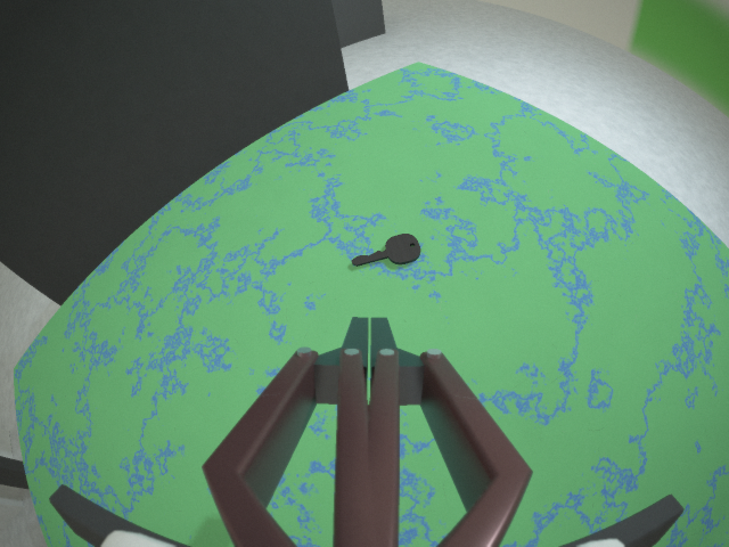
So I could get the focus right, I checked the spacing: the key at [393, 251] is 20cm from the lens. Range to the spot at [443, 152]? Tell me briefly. Depth: 25cm.
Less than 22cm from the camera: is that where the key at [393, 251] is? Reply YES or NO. YES
